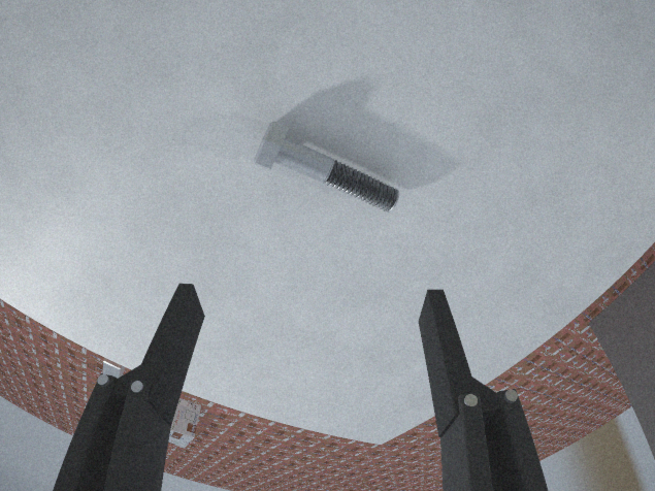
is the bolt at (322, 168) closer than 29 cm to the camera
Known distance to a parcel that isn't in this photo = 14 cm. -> yes
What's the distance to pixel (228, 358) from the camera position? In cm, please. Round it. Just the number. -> 41
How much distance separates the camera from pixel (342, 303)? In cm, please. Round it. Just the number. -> 35
